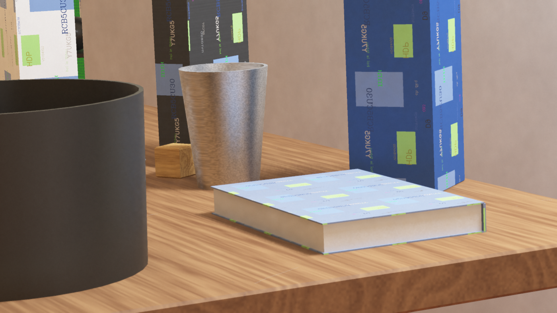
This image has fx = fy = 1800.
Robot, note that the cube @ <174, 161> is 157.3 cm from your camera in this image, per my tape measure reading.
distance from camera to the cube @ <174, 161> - 157.3 cm.
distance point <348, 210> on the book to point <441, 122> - 20.7 cm.
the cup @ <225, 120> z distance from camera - 148.9 cm.
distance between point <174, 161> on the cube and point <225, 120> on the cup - 10.2 cm.
